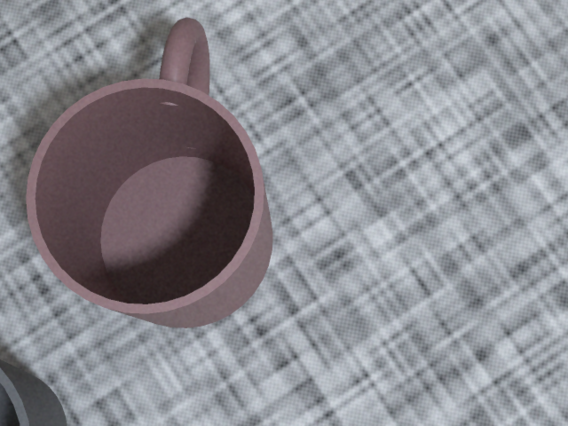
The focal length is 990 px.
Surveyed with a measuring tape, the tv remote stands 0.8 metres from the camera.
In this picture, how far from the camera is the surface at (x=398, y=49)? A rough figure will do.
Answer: 0.44 metres
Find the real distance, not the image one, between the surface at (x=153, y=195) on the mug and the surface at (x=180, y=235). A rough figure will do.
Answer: 0.02 metres
